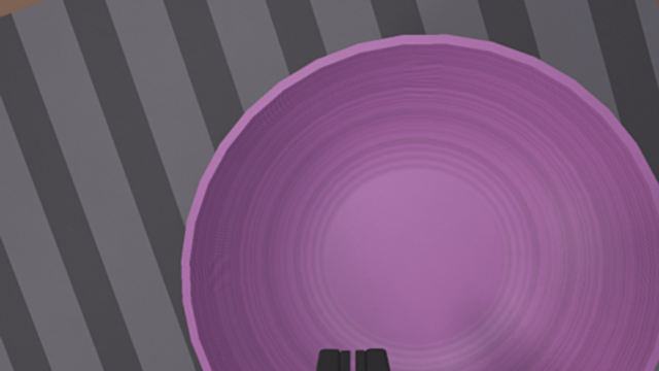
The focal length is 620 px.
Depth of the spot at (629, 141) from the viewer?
20.6 cm

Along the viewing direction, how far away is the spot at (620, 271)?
22.6 cm

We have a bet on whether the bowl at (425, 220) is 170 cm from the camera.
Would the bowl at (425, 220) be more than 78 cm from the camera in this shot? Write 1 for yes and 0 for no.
0

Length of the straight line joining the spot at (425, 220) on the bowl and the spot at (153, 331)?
12.7 cm

